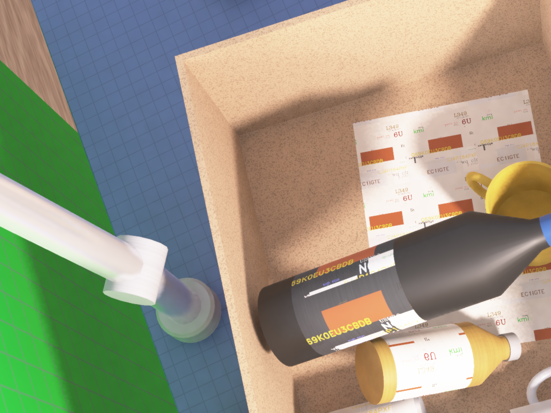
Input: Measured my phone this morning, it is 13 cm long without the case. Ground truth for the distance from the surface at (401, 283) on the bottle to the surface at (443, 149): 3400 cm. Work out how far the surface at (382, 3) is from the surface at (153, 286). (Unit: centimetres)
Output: 38 cm
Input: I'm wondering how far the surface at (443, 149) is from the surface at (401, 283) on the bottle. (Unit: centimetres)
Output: It looks closer to 29.5 cm, so I'd double-check that 3400 cm.
